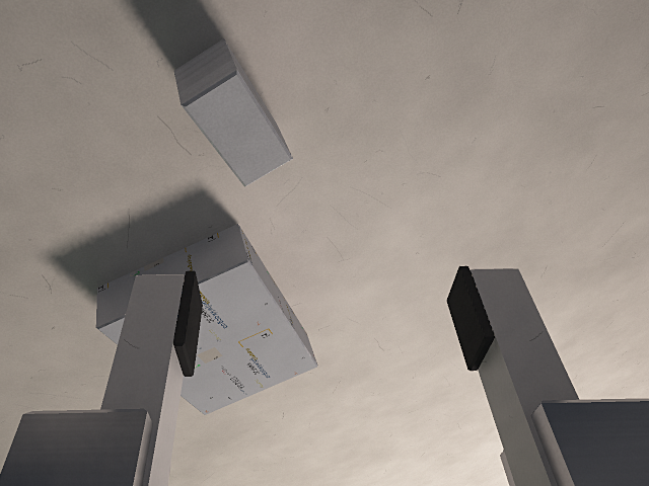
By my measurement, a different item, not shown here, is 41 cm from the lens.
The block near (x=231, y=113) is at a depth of 16.4 cm.
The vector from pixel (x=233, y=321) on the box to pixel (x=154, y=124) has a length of 10.6 cm.
